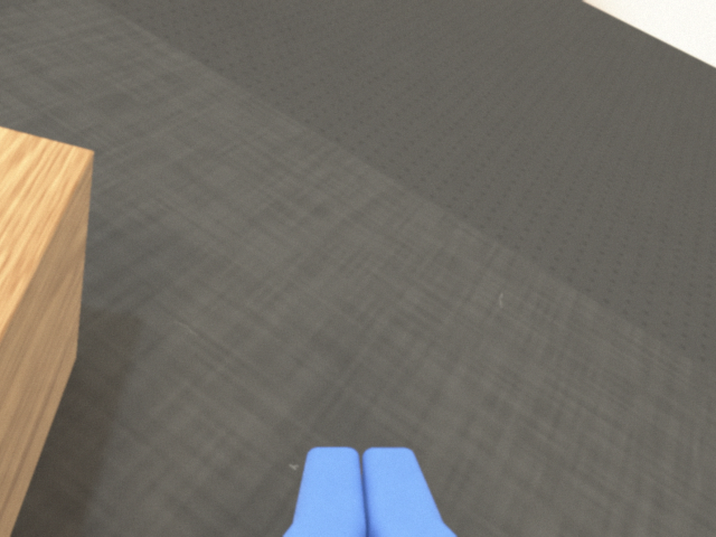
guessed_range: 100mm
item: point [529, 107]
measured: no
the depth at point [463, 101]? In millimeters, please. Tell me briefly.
Somewhere near 2349mm.
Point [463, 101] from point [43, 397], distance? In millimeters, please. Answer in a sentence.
It comes to 2311mm.
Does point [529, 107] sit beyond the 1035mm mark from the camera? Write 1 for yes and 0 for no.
1
